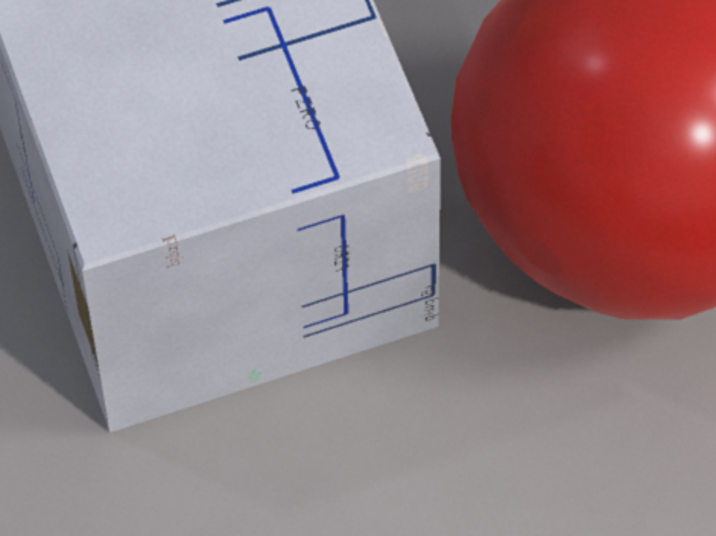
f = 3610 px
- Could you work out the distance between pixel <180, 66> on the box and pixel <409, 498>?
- 10.3 cm.
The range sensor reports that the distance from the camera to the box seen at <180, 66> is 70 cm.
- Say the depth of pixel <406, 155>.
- 69 cm.
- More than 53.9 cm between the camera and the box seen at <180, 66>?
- Yes.
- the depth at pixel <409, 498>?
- 73.3 cm.
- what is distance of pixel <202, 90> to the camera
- 69.7 cm.
